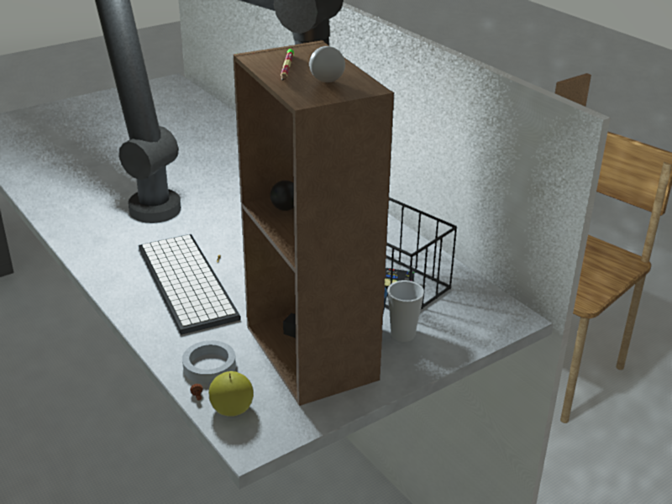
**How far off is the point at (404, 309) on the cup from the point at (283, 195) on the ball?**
0.34 m.

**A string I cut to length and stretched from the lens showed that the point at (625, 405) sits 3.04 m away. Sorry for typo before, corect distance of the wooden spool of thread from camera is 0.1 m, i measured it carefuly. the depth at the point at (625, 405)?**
3.04 m.

